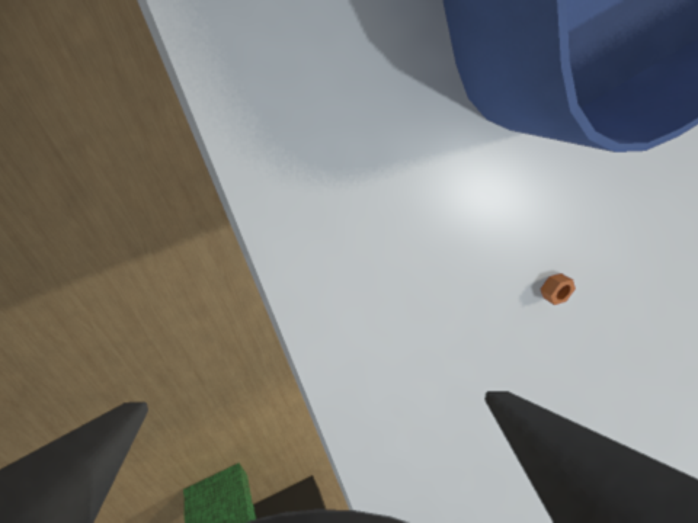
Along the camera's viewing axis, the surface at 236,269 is 1021 mm out.
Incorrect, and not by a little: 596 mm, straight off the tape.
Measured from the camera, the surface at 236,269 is 596 mm away.
